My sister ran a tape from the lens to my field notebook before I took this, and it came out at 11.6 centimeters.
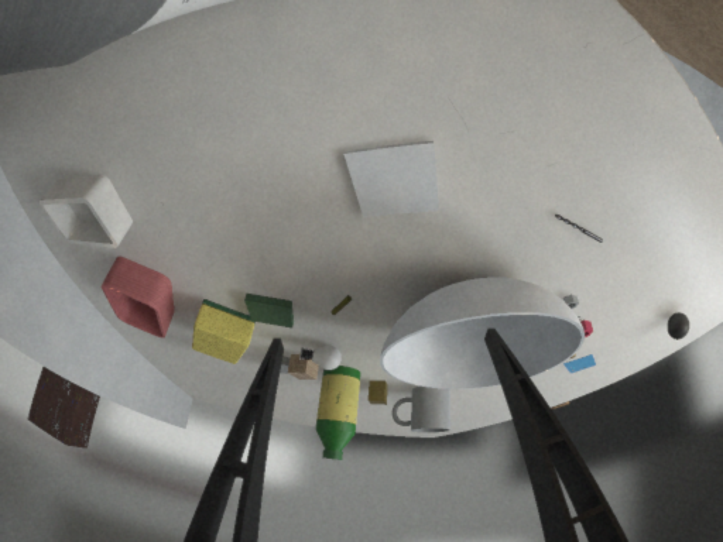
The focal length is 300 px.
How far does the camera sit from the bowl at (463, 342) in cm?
31.8
